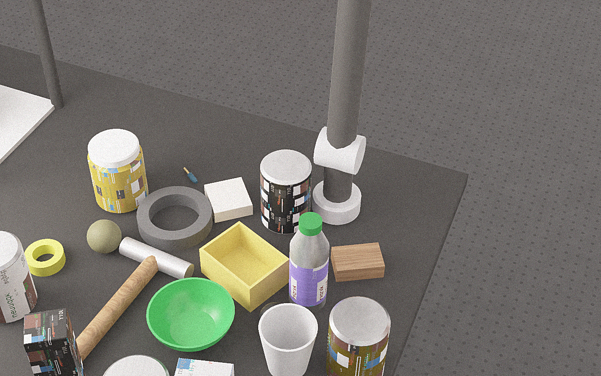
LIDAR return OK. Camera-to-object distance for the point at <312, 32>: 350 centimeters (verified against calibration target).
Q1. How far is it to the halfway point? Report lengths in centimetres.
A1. 175 centimeters

